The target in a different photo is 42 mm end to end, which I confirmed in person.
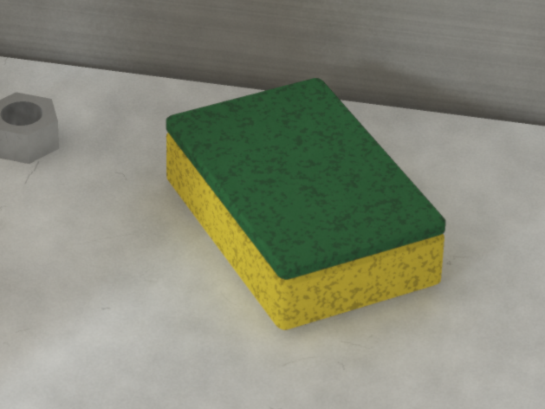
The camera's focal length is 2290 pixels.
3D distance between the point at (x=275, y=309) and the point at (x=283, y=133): 79 mm
